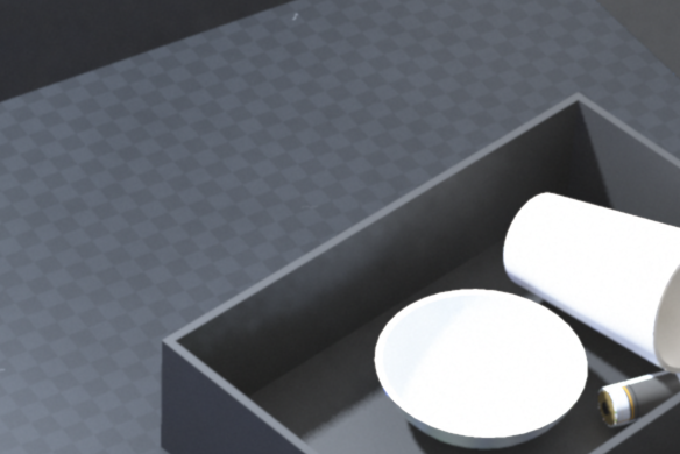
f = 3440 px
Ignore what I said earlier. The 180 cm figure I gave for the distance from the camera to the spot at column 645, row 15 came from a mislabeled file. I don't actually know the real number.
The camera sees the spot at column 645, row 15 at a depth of 338 cm.
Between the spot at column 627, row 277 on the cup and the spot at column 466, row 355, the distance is 10 cm.
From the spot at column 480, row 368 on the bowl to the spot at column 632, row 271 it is 10 cm.
